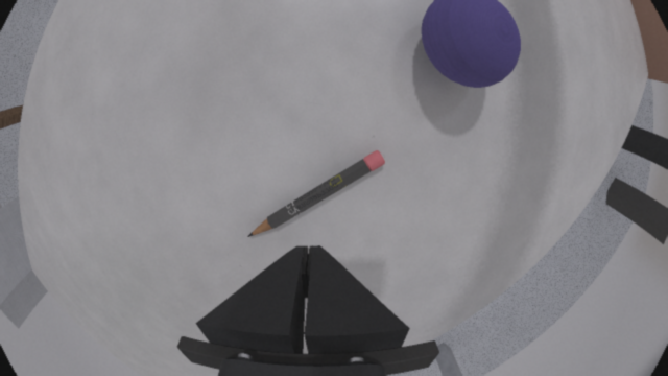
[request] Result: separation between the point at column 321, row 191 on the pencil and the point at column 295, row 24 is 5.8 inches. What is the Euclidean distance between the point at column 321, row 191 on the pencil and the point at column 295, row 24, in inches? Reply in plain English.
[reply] The 3D distance between the point at column 321, row 191 on the pencil and the point at column 295, row 24 comes to 5.8 inches.
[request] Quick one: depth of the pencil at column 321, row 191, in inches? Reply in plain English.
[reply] Relative to the camera, the pencil at column 321, row 191 sits at a depth of 7.8 inches.
